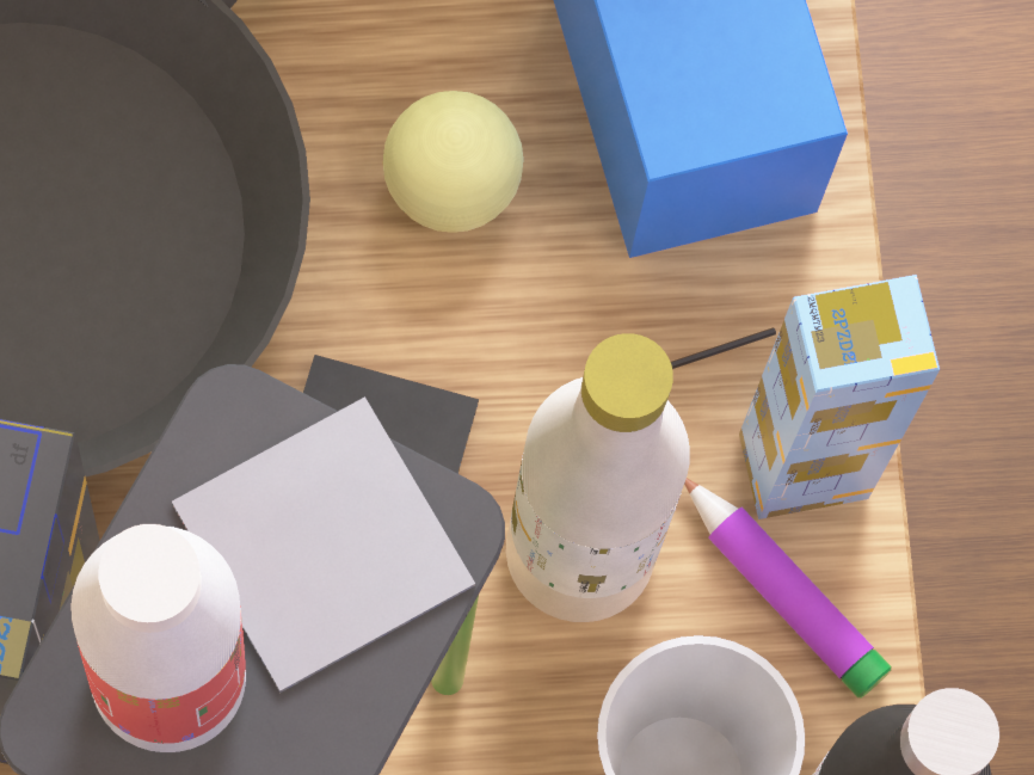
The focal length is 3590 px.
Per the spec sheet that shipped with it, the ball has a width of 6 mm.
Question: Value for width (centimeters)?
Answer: 6 mm can't be right. It looks like about 6 cm.

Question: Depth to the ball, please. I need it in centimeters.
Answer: 142 cm.

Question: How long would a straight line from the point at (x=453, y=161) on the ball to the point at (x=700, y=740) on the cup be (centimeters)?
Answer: 25 cm.

